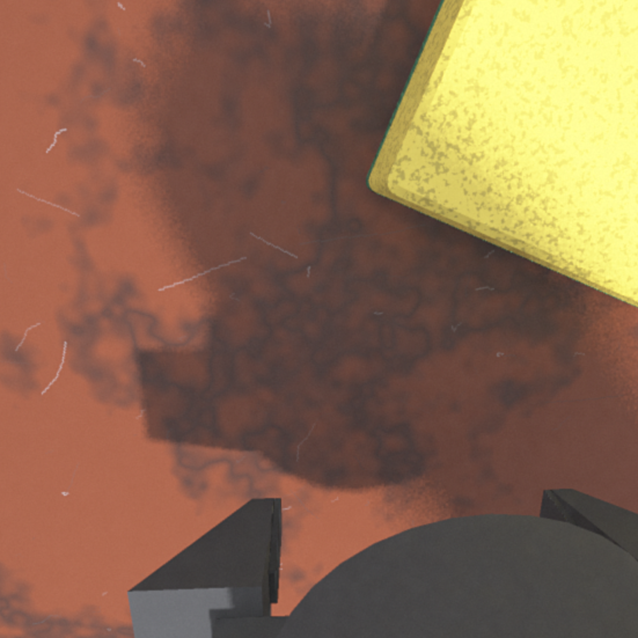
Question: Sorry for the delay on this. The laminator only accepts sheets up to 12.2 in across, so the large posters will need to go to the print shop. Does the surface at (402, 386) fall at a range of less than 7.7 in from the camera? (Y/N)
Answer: Y

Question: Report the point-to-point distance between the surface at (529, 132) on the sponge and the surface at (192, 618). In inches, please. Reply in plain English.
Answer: About 5.1 in apart.

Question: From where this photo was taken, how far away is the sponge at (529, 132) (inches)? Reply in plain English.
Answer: 4.1 in or so.

